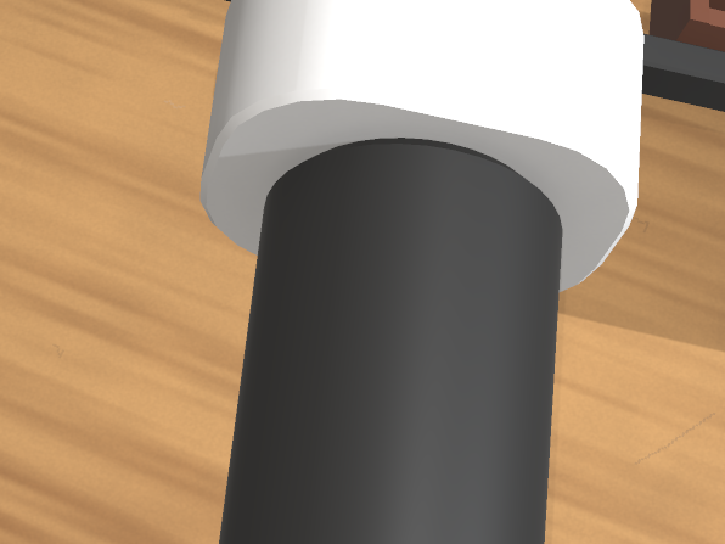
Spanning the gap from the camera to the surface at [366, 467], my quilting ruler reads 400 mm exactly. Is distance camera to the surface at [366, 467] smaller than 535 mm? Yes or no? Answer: Yes.
